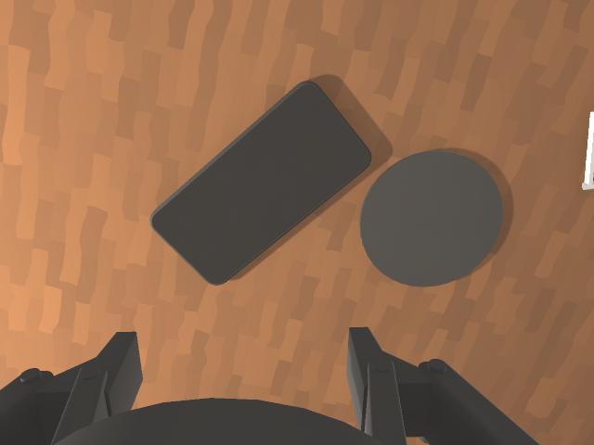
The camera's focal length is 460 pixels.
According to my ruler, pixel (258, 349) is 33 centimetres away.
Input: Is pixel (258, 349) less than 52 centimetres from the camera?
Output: yes
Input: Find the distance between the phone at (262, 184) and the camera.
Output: 28 centimetres
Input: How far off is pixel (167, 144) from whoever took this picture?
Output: 28 centimetres
